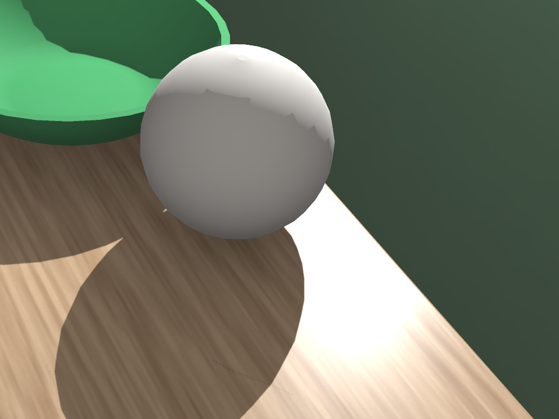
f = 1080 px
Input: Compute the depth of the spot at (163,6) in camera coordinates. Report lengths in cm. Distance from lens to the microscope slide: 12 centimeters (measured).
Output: Around 39.8 centimeters
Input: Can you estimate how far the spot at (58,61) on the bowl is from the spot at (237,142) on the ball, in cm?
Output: Around 13 centimeters
